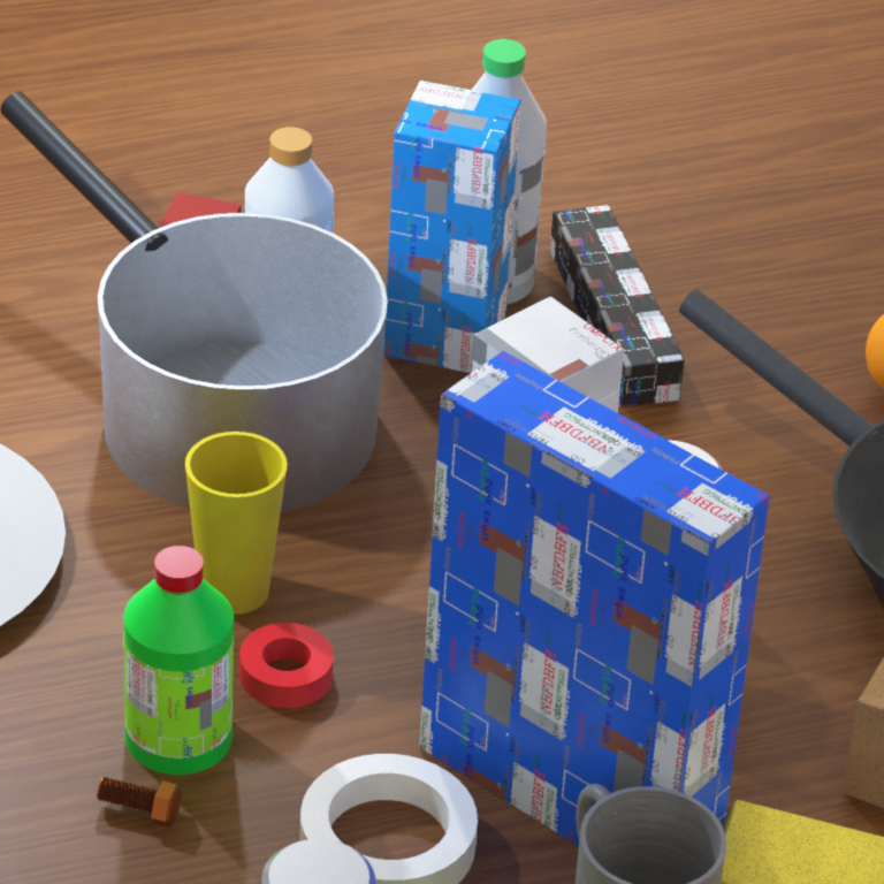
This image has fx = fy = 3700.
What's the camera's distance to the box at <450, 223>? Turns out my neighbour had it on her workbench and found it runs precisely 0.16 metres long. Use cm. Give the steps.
Actual size = 16.0 cm (given)
Opposite edges: (439, 365), (459, 88)
Size in pixels = √((459 - 439)² + (365 - 88)²) = 278 px
Depth = focal length · actual size / size in pixels = 3700 · 16.0 / 278 = 212.9 cm
